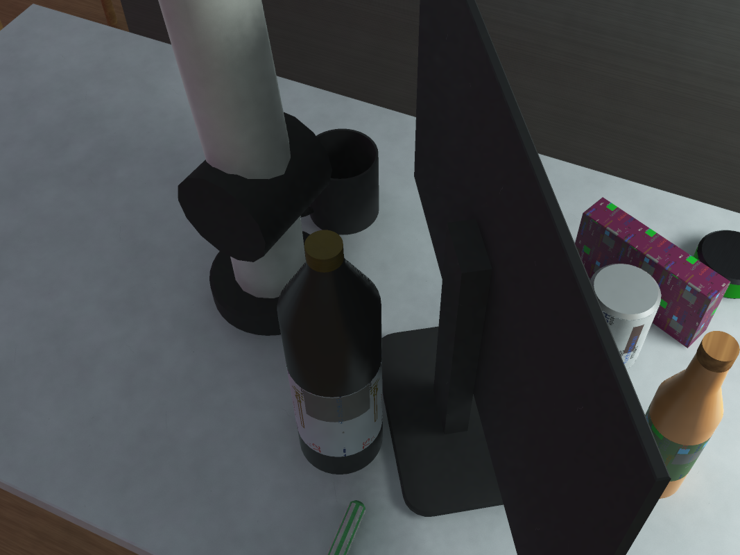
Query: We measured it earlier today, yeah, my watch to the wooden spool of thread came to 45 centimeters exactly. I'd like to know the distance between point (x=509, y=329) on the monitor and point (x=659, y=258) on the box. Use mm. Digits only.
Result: 346
